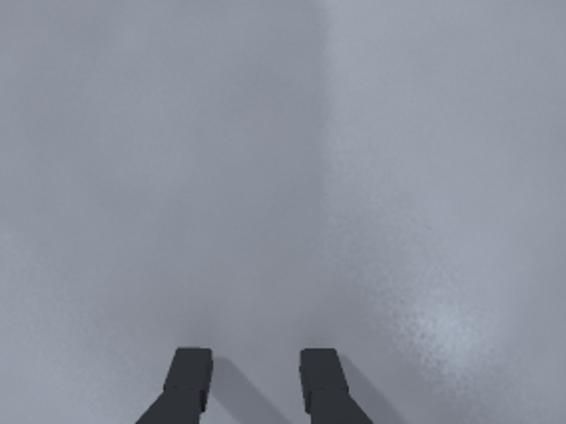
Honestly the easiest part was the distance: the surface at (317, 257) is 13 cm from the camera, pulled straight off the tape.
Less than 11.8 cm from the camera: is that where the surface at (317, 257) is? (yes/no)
No

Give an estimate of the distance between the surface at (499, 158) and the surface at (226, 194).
8.2 cm

